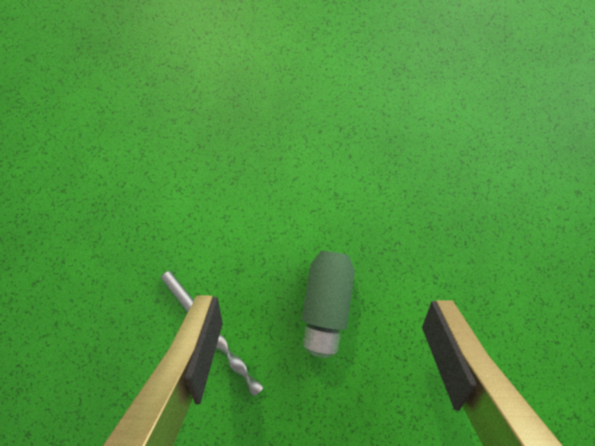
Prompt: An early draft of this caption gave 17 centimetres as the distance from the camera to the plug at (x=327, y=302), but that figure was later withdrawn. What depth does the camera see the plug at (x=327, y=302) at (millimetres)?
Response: 134 mm.

